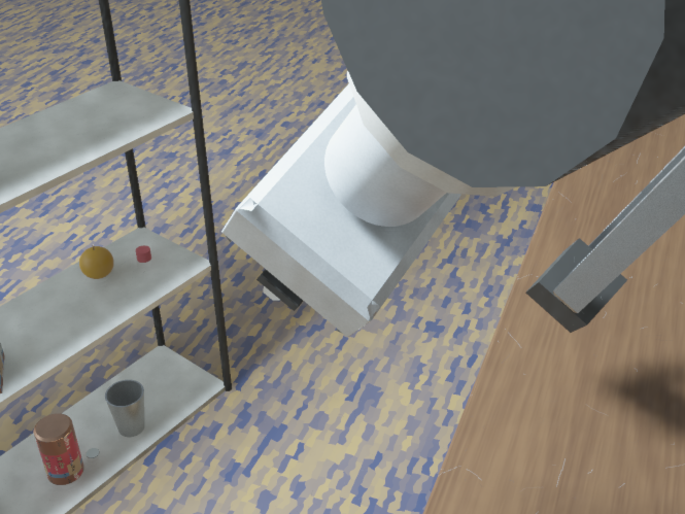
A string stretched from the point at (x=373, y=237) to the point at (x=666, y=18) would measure 164 mm.
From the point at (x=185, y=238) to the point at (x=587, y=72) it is 2060 mm.
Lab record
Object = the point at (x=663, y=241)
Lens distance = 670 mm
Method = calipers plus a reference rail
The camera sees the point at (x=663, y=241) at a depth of 670 mm.
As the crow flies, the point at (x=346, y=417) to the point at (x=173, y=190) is 993 mm.
